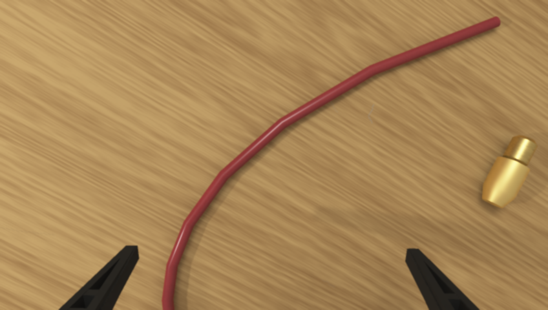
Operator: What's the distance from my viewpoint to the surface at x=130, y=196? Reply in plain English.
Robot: The distance between the lens and the surface at x=130, y=196 is 191 millimetres.
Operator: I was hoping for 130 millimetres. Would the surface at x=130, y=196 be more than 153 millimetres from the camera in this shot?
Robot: Yes
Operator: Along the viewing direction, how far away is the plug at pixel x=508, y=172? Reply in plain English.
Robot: Seen from the camera, the plug at pixel x=508, y=172 lies at a depth of 197 millimetres.
